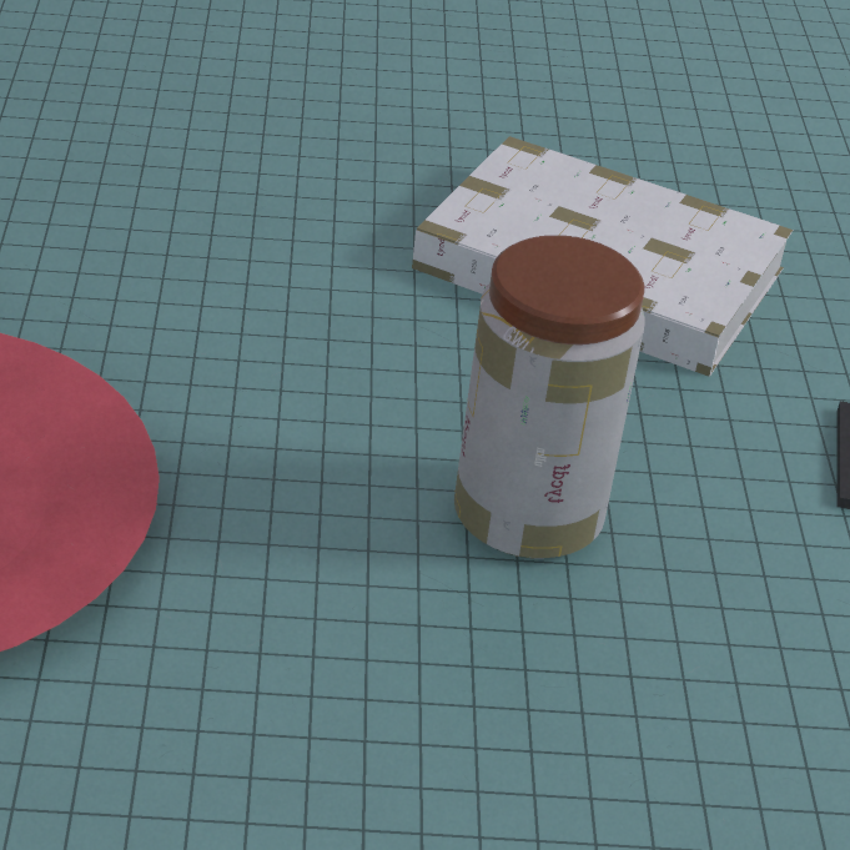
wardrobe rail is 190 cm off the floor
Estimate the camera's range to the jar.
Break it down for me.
Physical size ~ 15.8 cm
Edges: (514, 554), (578, 237)
Apparent size = sqrt((578 - 514)**2 + (554 - 237)**2) = 323 px
Focal length ~ 1870 px
Depth = focal length * physical size / apparent size = 1870 * 15.8 / 323 = 91.5 cm
